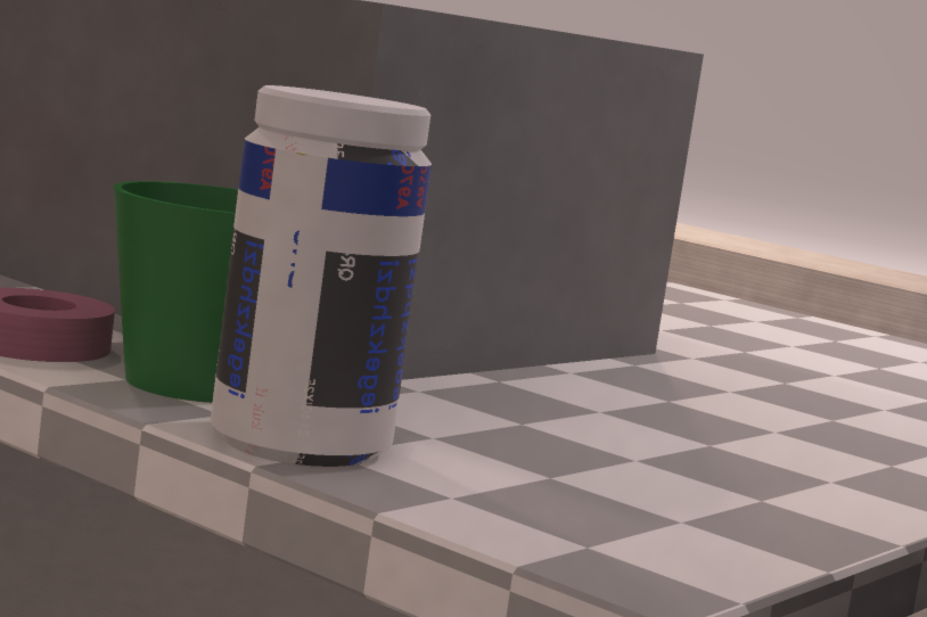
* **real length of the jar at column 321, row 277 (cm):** 13.4
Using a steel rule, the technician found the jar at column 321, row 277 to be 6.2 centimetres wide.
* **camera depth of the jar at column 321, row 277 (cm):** 54.5
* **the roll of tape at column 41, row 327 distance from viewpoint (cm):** 65.1
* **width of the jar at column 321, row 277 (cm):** 6.2
